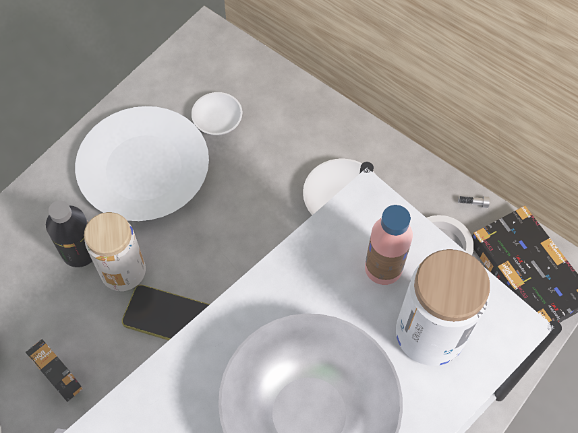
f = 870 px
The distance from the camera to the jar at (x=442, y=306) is 84 centimetres.
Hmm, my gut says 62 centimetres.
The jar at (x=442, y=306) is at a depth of 84 centimetres.
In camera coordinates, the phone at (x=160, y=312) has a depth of 130 centimetres.
